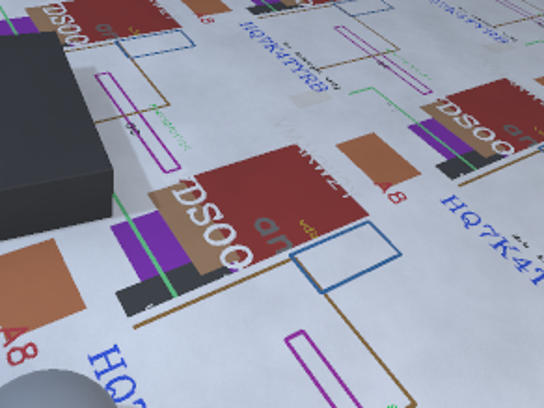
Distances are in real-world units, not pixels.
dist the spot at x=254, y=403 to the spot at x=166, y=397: 1.4 inches
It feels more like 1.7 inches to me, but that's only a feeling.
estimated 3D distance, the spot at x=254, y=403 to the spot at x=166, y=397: 1.4 inches
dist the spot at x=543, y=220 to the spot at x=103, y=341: 10.8 inches
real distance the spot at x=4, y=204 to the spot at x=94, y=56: 7.1 inches
